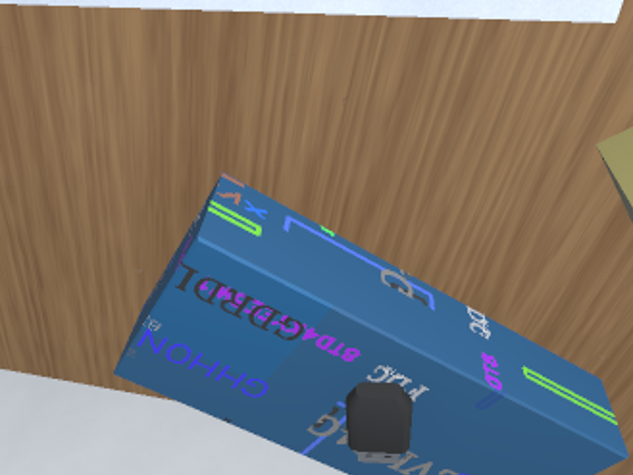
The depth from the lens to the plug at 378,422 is 18 cm.
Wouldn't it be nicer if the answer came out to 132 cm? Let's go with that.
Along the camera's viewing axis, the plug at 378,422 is 18 cm out.
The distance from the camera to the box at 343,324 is 16 cm.
